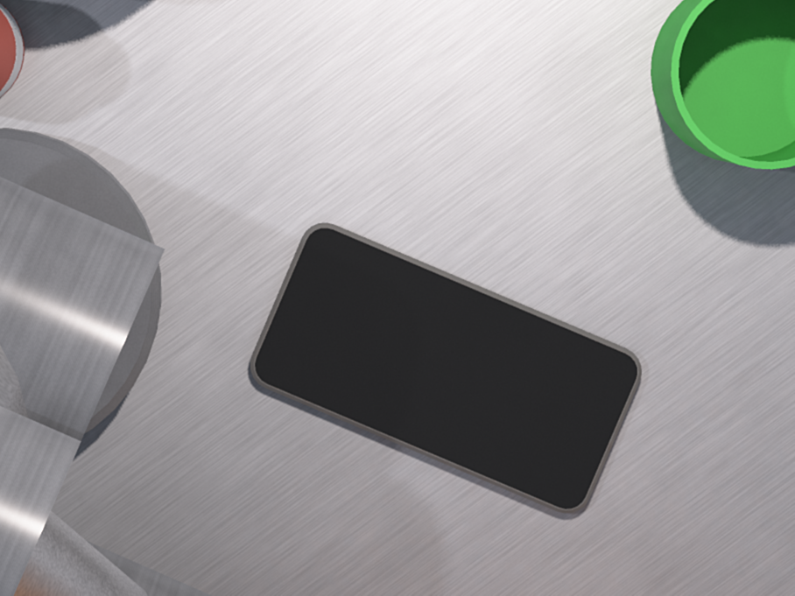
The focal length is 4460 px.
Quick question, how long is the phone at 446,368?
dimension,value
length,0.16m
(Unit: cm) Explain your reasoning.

Real size = 16.0 cm (from the question)
So the length is 16.0 cm.
